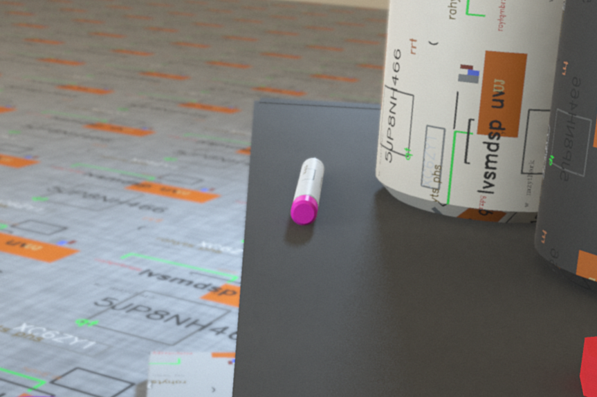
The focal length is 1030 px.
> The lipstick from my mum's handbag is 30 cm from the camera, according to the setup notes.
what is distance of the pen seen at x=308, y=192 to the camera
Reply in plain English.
Close to 36.9 cm.
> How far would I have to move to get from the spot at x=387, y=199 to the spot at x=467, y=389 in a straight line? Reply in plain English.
It comes to 17.3 cm.
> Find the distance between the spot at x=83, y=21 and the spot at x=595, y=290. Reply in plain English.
Approximately 336.5 cm.
